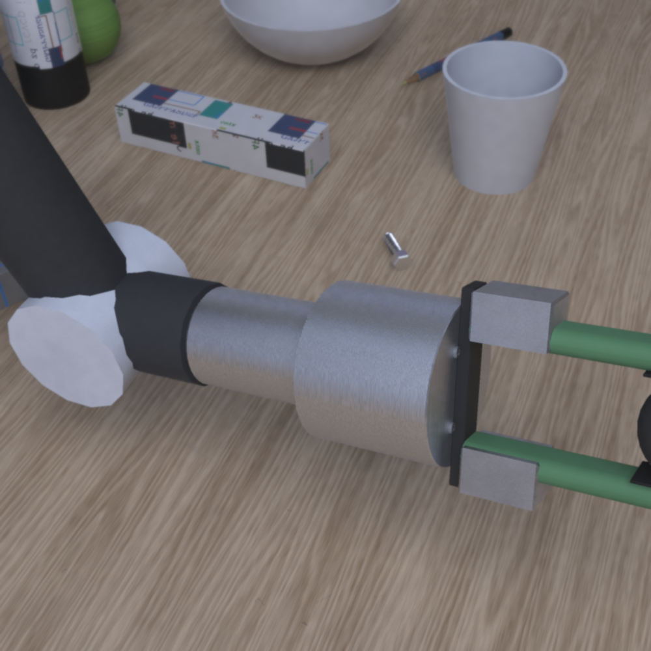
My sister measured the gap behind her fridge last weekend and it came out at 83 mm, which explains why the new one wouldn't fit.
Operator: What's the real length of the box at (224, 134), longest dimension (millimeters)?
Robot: ~183 mm
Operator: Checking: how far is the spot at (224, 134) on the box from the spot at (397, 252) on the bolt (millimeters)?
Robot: ~185 mm
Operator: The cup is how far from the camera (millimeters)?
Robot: ~697 mm
